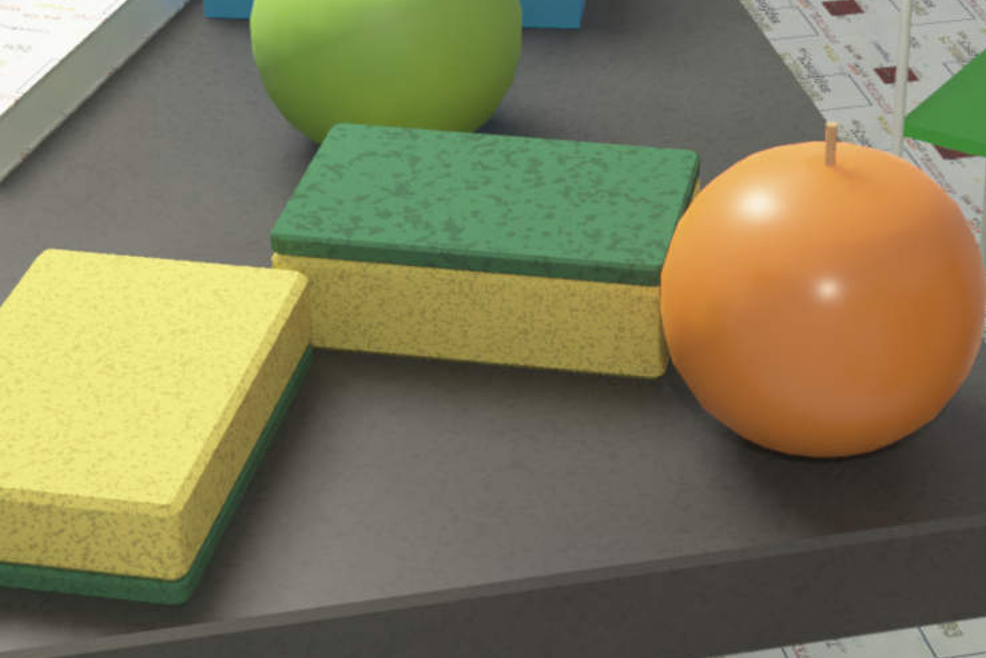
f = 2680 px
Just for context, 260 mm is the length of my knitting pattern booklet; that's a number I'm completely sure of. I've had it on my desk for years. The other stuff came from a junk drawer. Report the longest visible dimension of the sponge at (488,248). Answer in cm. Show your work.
Depth: about 65.5 cm
Opposite edges: (273, 228), (663, 264)
Size in pixels = sqrt((663 - 273)^2 + (264 - 228)^2) = 392 px
True size = depth * size in pixels / focal length = 65.5 * 392 / 2680 = 9.6 cm
